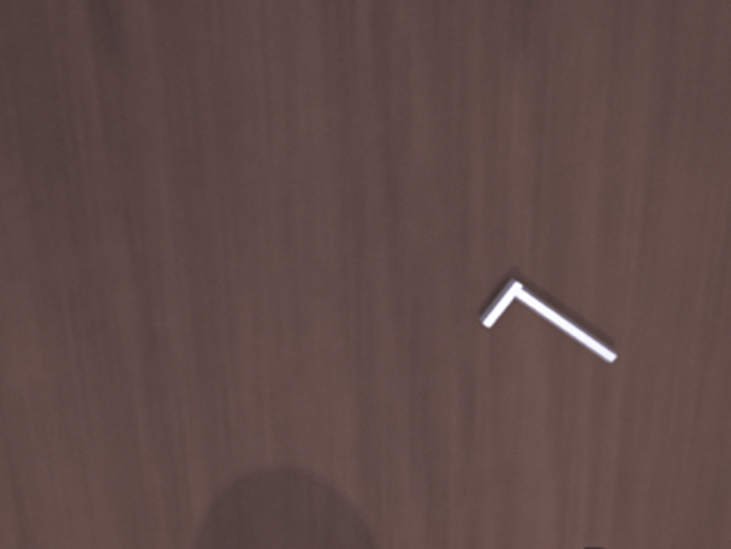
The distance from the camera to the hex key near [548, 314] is 17.6cm.
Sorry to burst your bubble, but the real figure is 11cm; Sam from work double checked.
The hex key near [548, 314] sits 11cm from the camera.
